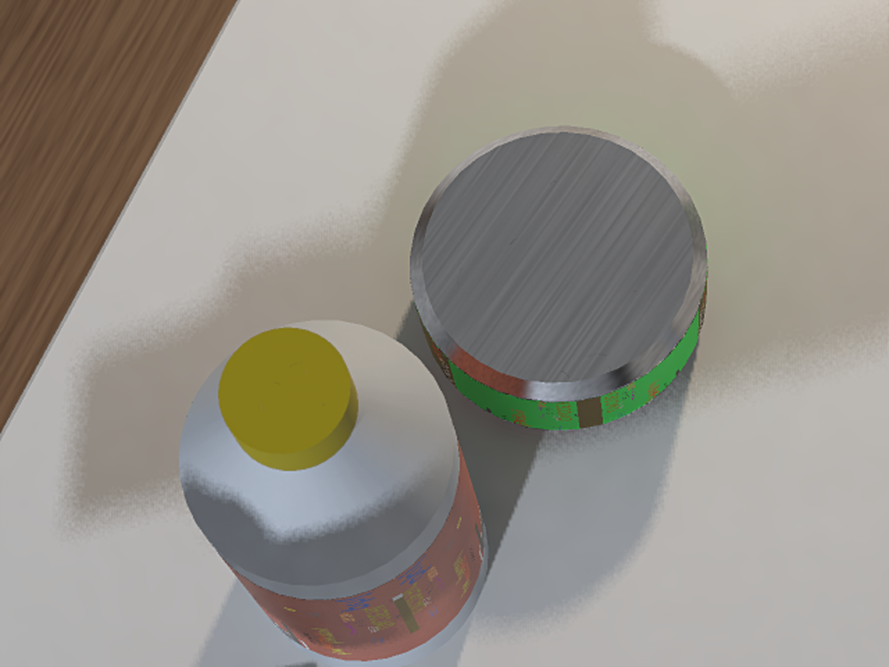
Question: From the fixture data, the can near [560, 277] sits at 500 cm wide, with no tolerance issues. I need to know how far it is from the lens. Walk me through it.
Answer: 500 cm can't be right, so I'll go by the picture.
Actual size ≈ 8.4 cm
Endpoints: (410, 277), (706, 277)
Size in pixels = 706 - 410 = 296 px
Focal length ≈ 2110 px
Distance from the camera = focal length · actual size / size in pixels = 2110 · 8.4 / 296 = 59.9 cm
